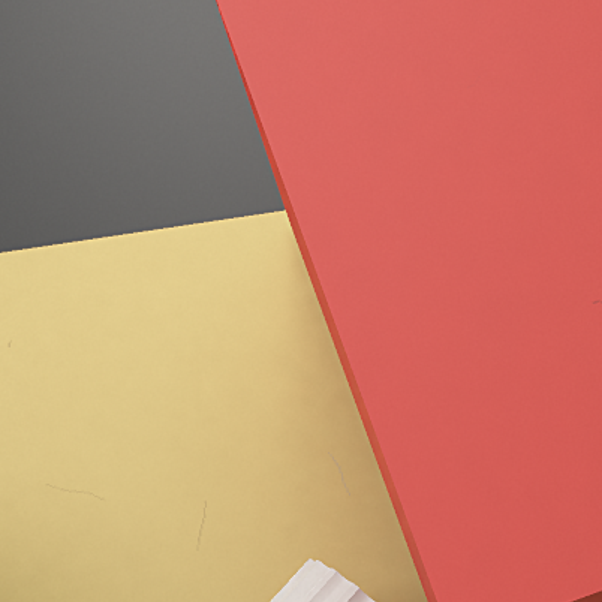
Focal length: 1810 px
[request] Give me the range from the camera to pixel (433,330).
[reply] Approx. 23.2cm
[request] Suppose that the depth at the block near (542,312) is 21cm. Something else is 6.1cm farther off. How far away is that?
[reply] 27.1cm
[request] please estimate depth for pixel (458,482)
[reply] Approx. 20.2cm
